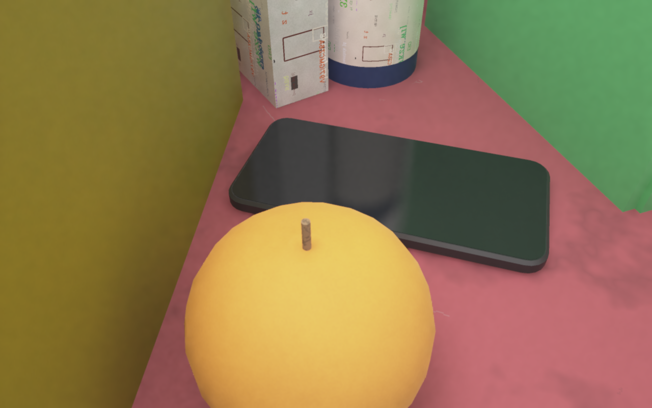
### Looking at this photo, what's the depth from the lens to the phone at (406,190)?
Approximately 258 millimetres

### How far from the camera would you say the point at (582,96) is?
Approximately 266 millimetres

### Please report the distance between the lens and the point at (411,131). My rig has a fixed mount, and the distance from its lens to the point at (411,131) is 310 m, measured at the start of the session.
It looks closer to 306 millimetres, so I'd double-check that 310 m.

